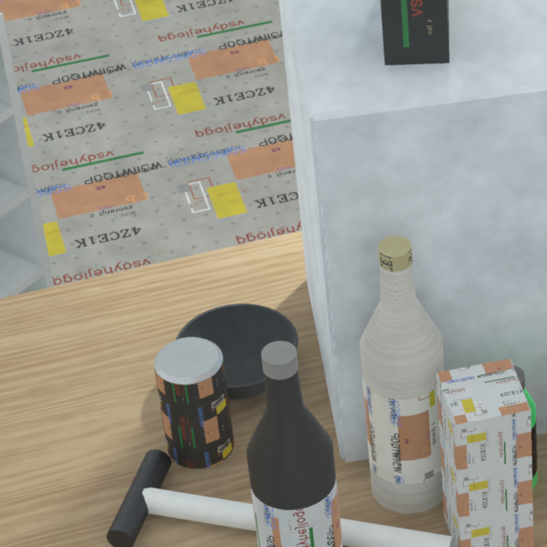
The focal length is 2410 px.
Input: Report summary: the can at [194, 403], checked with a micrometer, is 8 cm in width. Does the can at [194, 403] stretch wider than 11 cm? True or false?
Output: false
